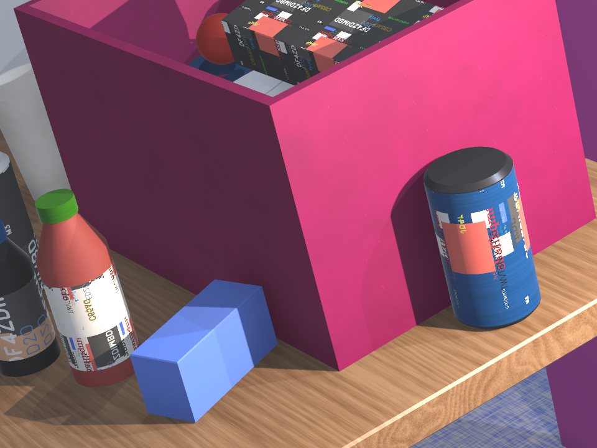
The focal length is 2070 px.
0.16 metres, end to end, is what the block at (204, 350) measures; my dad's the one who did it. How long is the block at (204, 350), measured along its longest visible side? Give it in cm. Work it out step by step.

Physical span = 16.0 cm (your figure)
So the length is 16.0 cm.
